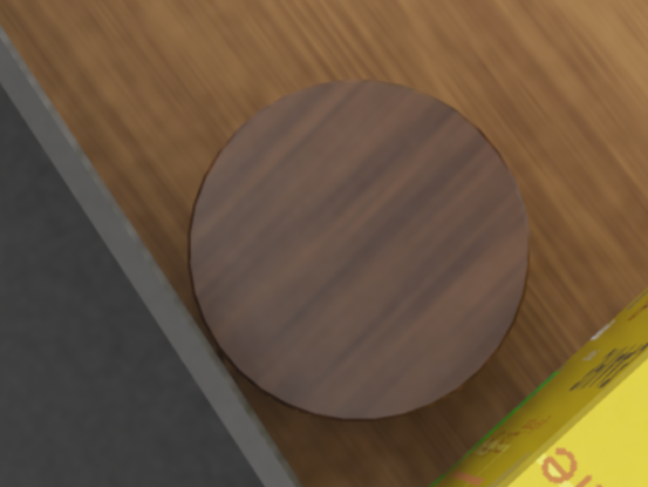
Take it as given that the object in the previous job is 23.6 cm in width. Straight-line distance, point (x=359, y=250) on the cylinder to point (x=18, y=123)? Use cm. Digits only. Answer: 6.4
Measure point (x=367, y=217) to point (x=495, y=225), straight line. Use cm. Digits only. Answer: 1.9
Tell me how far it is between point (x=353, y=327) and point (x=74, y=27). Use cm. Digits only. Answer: 7.3
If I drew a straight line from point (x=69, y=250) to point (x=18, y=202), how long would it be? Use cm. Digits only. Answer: 1.1
